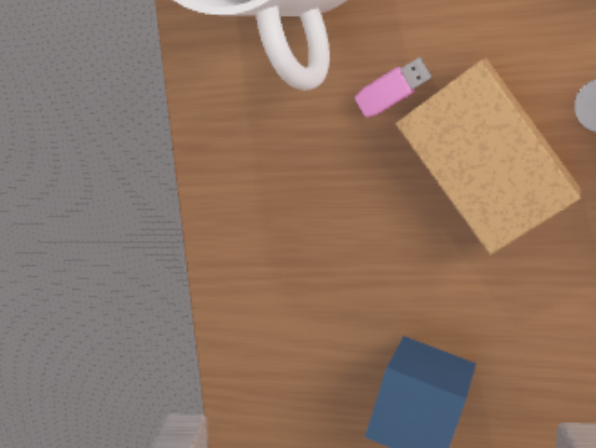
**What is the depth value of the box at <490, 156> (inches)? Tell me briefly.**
The distance between the lens and the box at <490, 156> is 14.1 in.

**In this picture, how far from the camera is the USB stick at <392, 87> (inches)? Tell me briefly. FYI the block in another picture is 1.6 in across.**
Relative to the camera, the USB stick at <392, 87> sits at a depth of 15.1 in.

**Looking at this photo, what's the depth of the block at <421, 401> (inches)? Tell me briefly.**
The distance from the camera to the block at <421, 401> is 15.2 in.

